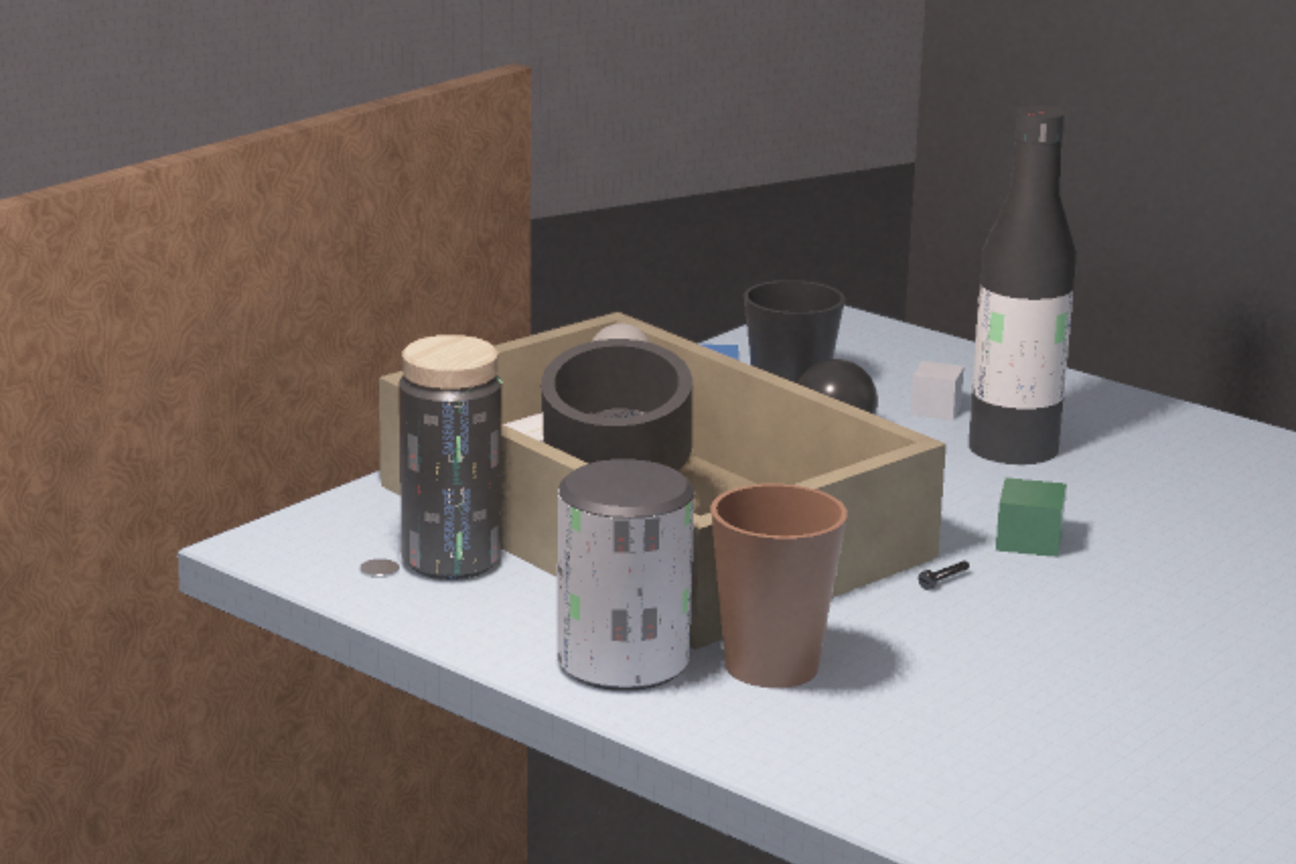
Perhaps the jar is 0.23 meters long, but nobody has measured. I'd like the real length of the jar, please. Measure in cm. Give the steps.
Distance from the camera ~ 158.8 cm
Edges: (450, 335), (450, 579)
Size in the image = 579 - 335 = 244 px
Focal length ~ 2690 px
Physical size = distance from the camera * size in the image / focal length = 158.8 * 244 / 2690 = 14.4 cm
